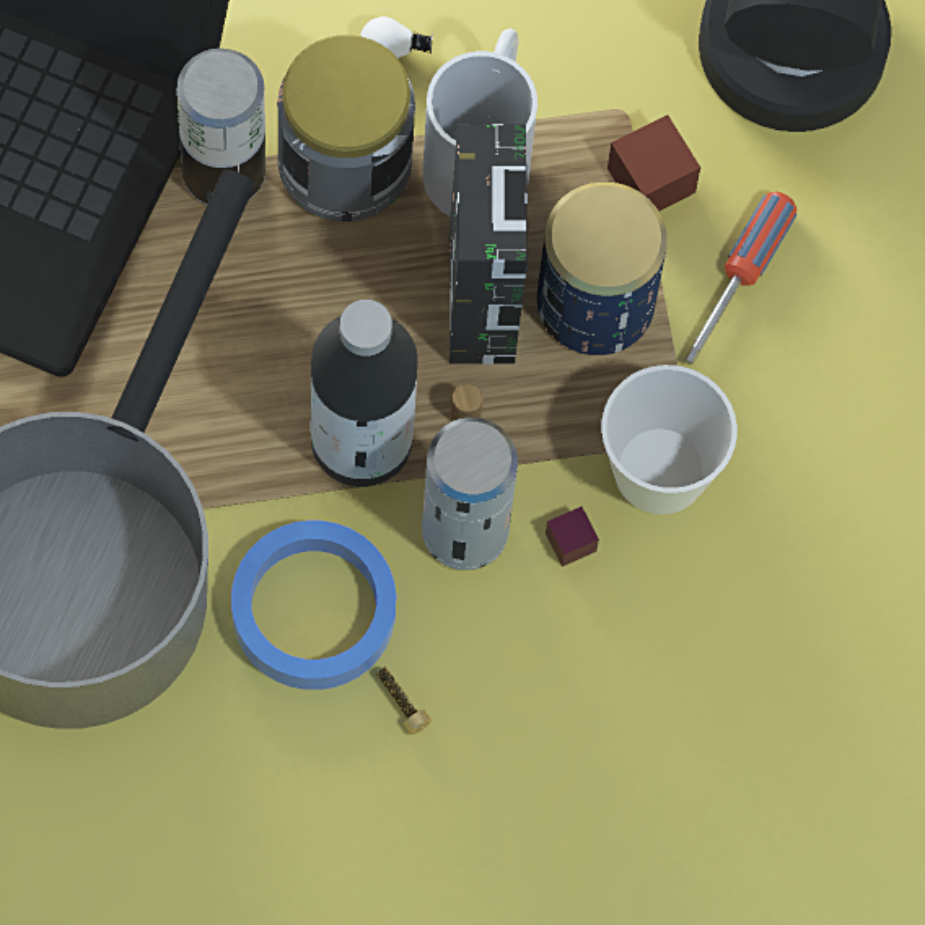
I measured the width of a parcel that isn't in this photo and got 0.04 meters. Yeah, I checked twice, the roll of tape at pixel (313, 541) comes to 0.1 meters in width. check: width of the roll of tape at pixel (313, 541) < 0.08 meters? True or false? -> false
